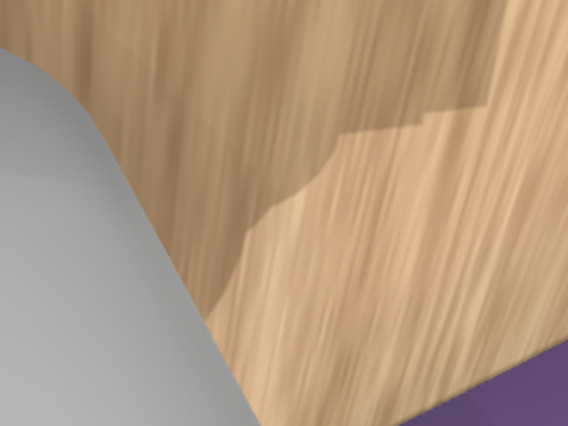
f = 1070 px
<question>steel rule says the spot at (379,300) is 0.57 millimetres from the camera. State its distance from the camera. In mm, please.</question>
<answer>0.57 millimetres can't be right. It looks like about 171 millimetres.</answer>
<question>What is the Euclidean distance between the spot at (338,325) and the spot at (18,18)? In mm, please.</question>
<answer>74 millimetres.</answer>
